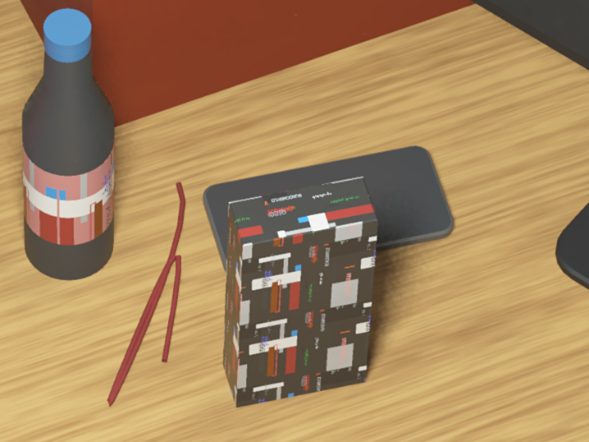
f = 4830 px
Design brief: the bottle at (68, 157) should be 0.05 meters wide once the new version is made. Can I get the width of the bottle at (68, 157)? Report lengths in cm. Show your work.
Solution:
Depth ≈ 312.4 cm
Edges: (22, 145), (114, 145)
Size in the image = 114 - 22 = 92 px
True size = depth · size in the image / focal length = 312.4 · 92 / 4830 = 6.0 cm
